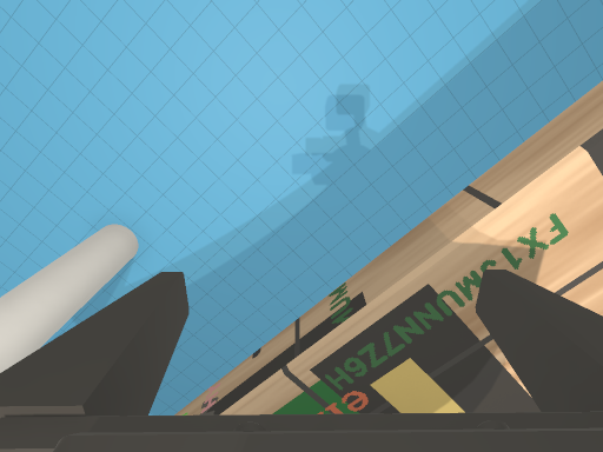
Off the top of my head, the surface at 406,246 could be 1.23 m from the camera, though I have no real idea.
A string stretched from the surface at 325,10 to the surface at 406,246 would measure 0.63 m.
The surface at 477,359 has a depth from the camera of 0.14 m.
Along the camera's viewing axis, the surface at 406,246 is 0.15 m out.
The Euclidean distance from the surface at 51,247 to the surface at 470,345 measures 0.91 m.
